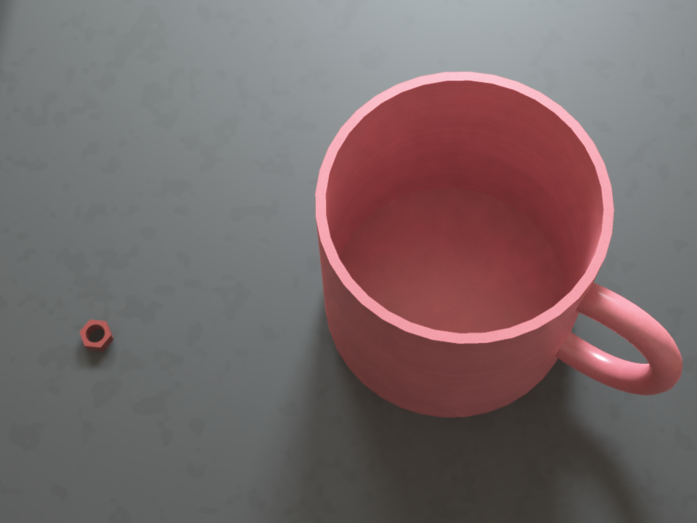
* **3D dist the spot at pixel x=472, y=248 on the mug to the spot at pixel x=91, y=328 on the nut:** 5.4 in
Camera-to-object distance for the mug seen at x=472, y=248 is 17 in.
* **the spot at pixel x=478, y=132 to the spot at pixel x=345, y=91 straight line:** 3 in
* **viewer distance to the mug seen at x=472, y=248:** 17 in
